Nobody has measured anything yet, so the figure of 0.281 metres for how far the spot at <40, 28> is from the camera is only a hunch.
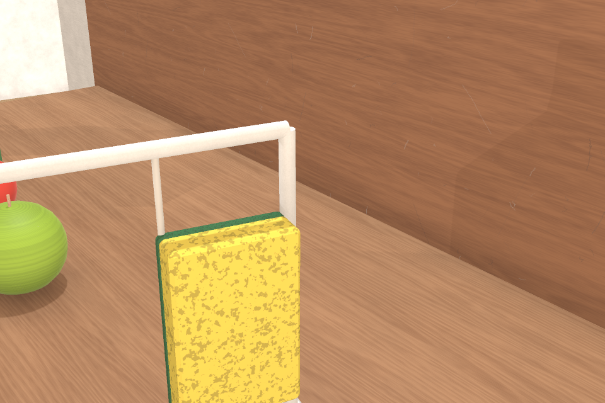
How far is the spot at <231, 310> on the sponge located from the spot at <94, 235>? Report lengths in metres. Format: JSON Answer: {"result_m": 0.384}
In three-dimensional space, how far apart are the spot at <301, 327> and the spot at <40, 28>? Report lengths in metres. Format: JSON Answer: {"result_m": 3.756}
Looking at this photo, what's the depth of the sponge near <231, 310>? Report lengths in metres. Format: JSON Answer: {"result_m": 0.388}
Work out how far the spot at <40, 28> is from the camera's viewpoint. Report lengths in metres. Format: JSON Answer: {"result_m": 3.944}
